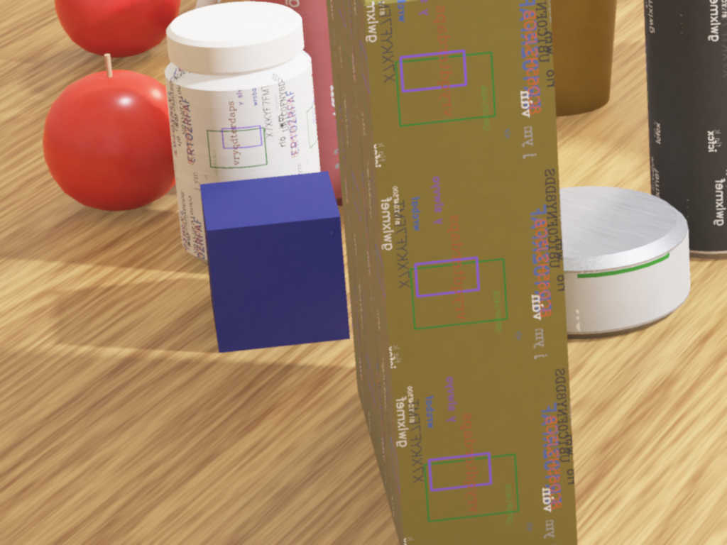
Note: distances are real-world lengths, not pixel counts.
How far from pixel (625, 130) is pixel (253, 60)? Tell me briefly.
Roughly 23.6 cm in a straight line.

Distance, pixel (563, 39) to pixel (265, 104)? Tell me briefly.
That's roughly 21.6 cm.

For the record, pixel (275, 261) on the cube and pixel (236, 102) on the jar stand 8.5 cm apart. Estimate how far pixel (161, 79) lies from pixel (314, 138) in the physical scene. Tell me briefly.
It comes to 25.8 cm.

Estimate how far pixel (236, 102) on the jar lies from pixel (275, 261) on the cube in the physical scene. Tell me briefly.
It comes to 8.5 cm.

